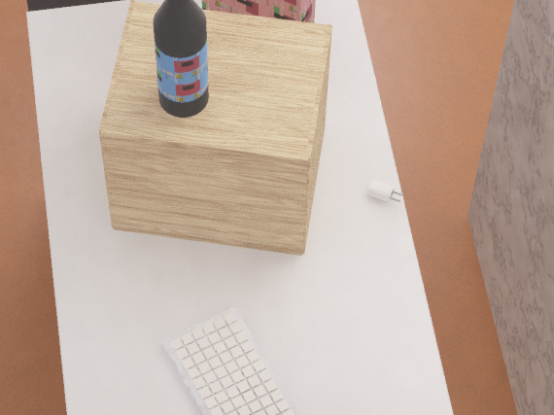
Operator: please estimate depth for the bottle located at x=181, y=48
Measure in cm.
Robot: 237
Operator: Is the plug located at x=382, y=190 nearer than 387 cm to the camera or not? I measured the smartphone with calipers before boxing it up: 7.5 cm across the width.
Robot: yes
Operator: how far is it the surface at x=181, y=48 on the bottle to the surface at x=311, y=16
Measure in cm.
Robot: 48
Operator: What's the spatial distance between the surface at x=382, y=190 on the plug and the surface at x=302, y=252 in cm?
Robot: 17
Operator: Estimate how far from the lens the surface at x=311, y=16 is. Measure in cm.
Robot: 279
